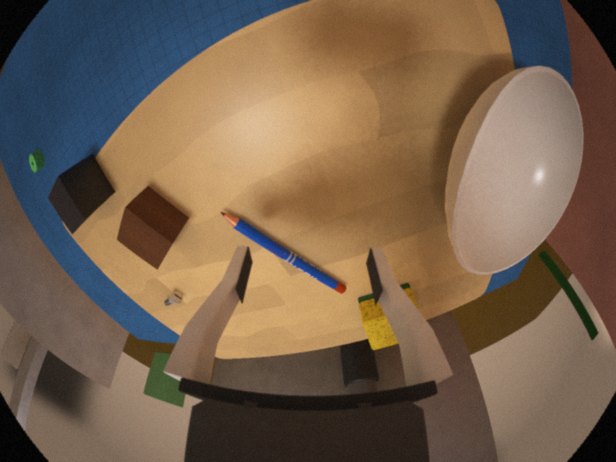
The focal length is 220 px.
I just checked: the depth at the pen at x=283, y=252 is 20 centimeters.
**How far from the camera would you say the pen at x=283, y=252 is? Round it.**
Relative to the camera, the pen at x=283, y=252 sits at a depth of 20 centimeters.

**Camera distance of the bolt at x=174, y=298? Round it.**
The z-distance from the camera to the bolt at x=174, y=298 is 24 centimeters.

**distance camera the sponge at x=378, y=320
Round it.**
The distance between the lens and the sponge at x=378, y=320 is 23 centimeters.

